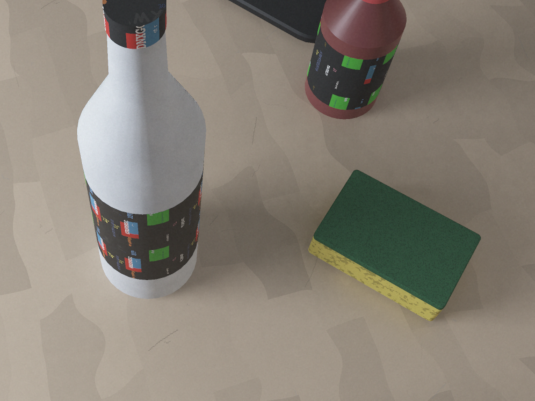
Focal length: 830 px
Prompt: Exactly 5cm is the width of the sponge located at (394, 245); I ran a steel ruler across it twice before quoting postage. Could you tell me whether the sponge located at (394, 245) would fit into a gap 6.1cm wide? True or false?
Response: True

